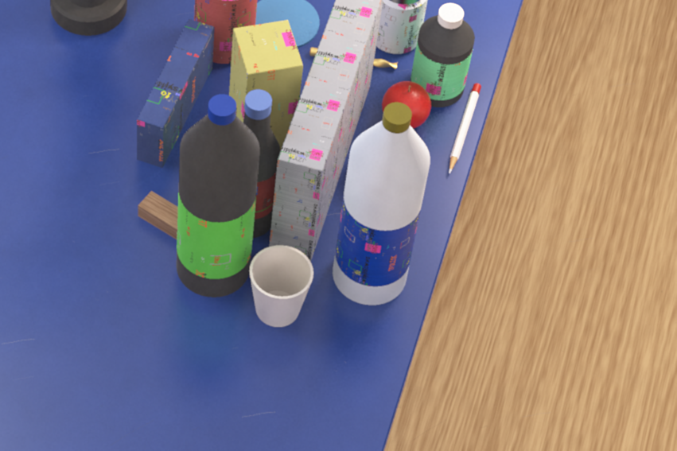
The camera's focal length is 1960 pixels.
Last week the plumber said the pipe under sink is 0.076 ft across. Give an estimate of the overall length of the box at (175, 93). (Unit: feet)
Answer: 0.6 ft
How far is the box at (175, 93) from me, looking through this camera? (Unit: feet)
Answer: 7.8 ft
